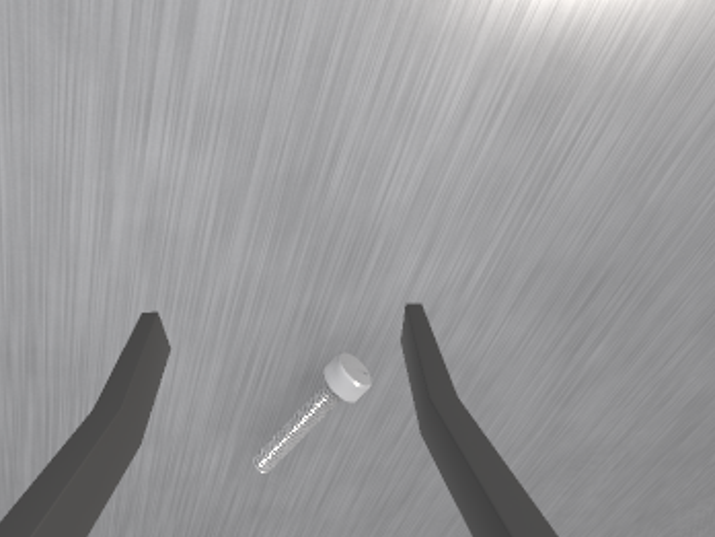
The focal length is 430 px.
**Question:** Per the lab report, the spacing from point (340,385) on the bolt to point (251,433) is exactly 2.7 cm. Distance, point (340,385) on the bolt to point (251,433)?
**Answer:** 2.7 cm.

